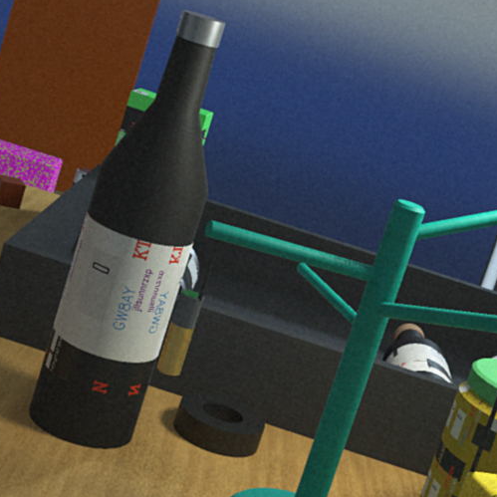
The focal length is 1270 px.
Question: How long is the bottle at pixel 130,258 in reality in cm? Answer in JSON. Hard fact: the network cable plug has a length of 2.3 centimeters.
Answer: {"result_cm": 30.3}

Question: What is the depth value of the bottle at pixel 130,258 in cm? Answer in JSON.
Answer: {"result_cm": 84.4}

